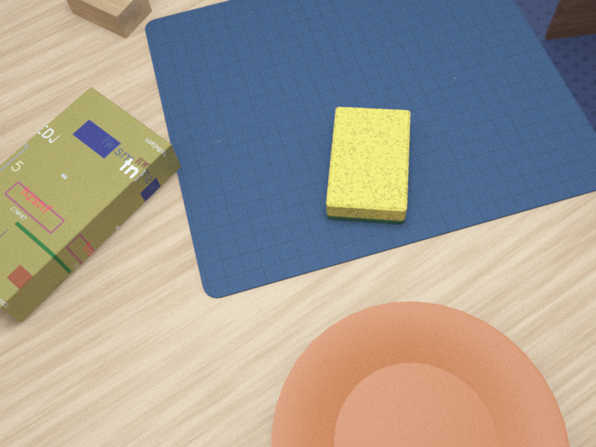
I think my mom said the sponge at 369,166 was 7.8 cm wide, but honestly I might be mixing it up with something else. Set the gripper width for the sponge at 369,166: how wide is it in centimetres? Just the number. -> 6.2
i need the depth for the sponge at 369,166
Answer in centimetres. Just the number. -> 50.5
